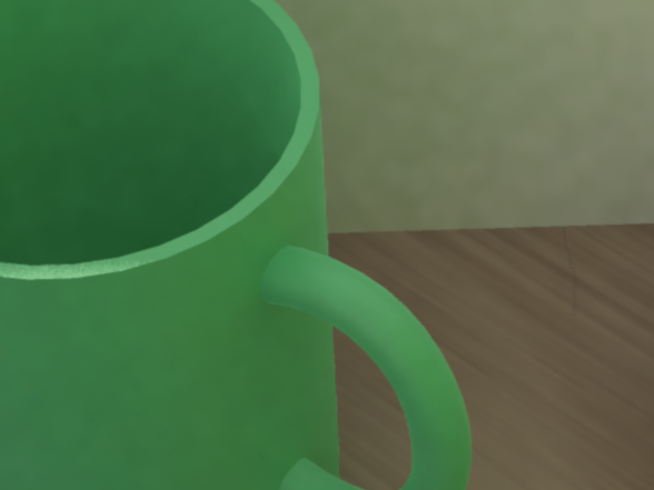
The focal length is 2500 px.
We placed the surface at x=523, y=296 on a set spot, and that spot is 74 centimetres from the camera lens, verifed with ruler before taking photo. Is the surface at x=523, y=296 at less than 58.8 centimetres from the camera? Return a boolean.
false
